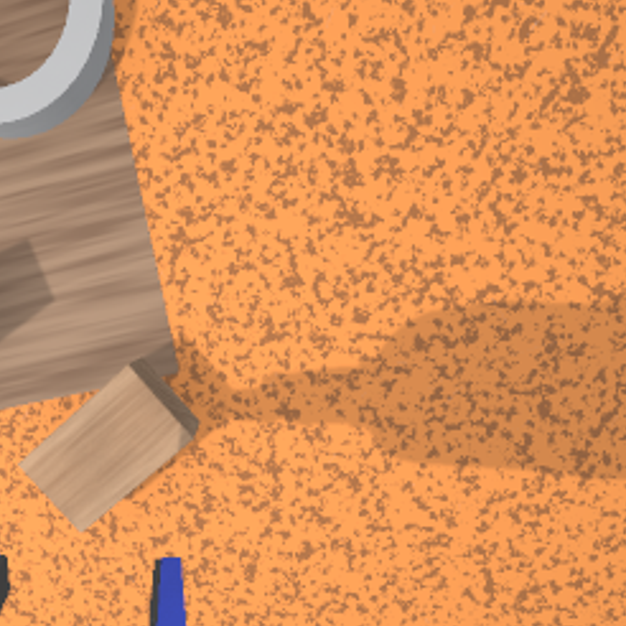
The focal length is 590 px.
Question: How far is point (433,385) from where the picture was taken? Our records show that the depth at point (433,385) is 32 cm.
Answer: 32 cm

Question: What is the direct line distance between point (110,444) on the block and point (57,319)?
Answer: 8.1 cm

